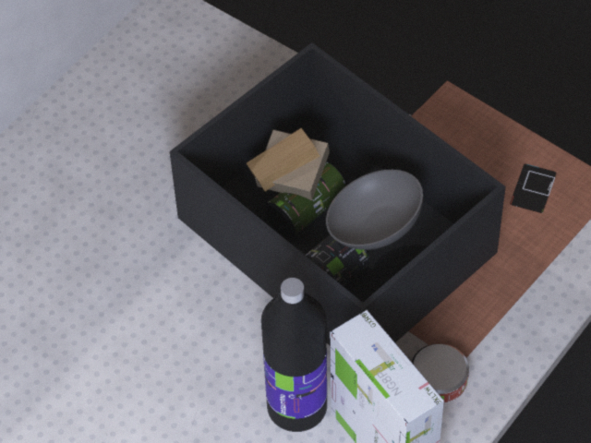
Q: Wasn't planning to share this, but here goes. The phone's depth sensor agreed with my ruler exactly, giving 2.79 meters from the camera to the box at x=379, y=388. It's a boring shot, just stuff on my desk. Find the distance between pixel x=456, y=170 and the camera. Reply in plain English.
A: The camera is 3.16 meters from pixel x=456, y=170.
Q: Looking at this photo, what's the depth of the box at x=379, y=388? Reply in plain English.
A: Depth: 2.79 meters.
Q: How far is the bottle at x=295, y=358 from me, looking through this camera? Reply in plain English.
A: It's 2.85 meters away.
